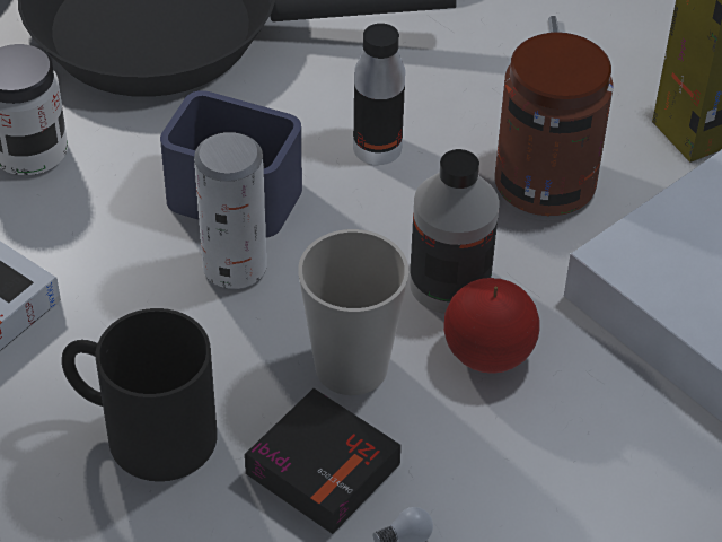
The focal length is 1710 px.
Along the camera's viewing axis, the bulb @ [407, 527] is 1.23 metres out.
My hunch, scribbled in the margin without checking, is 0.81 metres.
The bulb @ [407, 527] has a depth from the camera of 1.23 metres.
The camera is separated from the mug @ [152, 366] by 1.3 metres.
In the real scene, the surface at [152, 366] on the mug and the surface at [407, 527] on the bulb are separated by 0.23 metres, point to point.
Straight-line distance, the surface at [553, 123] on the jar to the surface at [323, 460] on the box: 0.34 metres.
